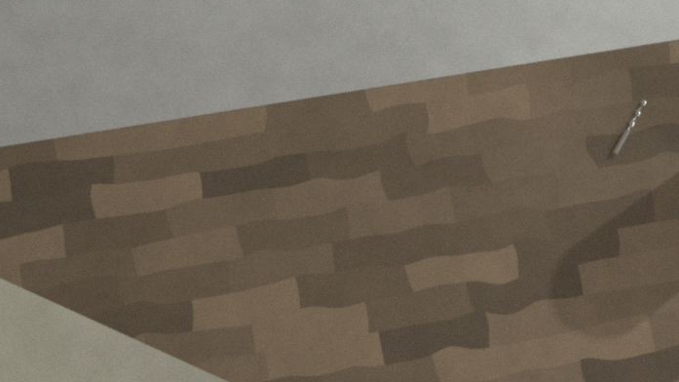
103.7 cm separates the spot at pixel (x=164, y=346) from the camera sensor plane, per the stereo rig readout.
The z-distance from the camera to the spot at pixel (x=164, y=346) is 103.7 cm.
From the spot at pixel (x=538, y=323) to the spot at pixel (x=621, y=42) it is 115.2 cm.
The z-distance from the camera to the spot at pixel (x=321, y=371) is 103.5 cm.
